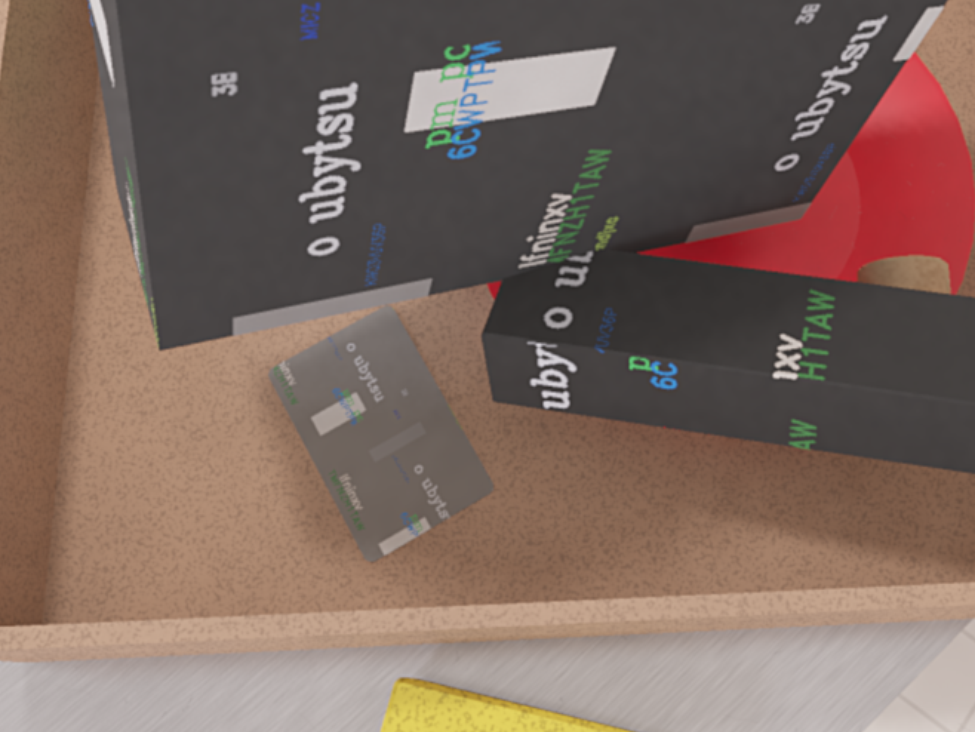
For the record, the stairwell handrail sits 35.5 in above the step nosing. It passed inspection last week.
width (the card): 2.1 in
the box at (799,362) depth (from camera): 14.7 in
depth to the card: 18.1 in
